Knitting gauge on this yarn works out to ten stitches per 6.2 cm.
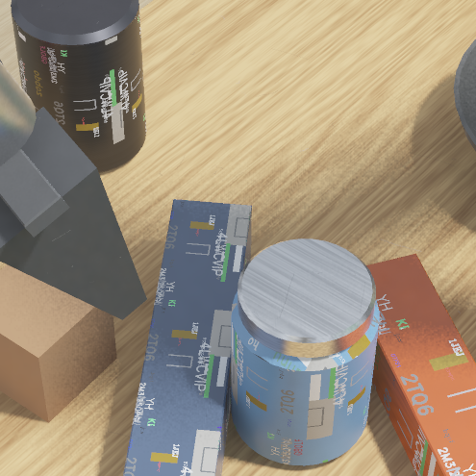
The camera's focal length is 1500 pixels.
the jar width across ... 7.1 cm
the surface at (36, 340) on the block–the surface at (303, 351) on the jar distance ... 14.8 cm
